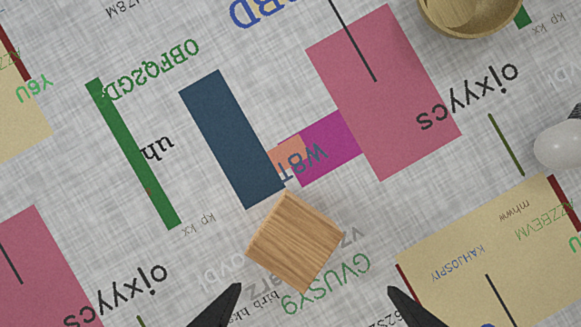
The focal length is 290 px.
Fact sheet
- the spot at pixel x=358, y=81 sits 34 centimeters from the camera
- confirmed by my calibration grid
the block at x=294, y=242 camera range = 27 centimeters
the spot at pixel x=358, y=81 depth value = 34 centimeters
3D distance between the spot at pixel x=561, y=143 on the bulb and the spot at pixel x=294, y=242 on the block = 29.7 centimeters
